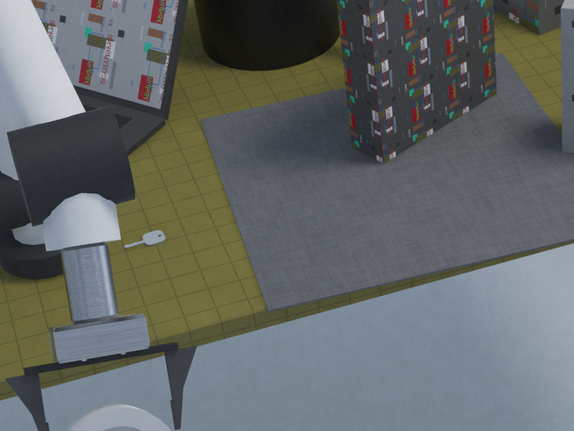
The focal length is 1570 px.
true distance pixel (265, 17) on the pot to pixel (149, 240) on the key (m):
0.4
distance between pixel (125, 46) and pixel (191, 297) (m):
0.5
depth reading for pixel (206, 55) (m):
2.2
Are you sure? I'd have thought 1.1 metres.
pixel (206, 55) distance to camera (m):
2.2
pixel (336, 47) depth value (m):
2.1
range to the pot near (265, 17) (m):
2.1
